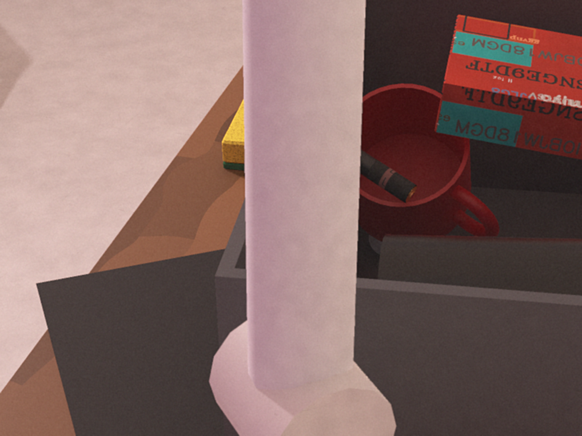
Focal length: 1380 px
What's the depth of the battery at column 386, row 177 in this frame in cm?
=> 92.3
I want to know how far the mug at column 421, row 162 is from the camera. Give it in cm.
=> 102.1
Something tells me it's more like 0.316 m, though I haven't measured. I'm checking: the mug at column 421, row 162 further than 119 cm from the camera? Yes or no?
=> No
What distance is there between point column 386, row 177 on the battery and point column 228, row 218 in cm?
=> 20
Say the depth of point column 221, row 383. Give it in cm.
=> 64.6
